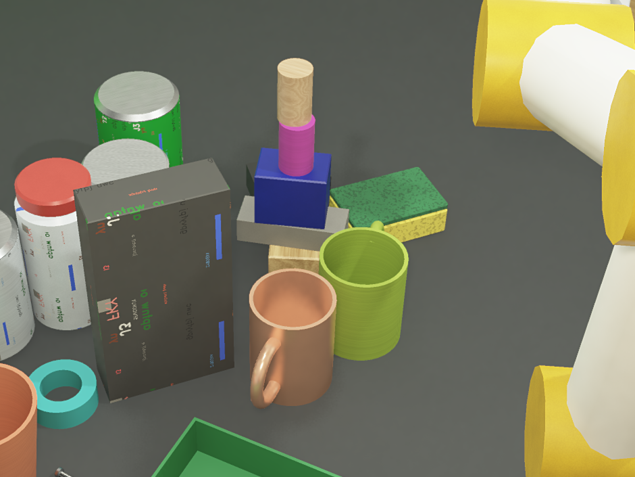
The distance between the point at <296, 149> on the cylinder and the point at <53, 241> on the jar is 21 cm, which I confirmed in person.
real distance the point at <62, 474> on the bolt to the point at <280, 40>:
62.4 cm.
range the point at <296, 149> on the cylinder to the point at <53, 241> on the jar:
21 cm.
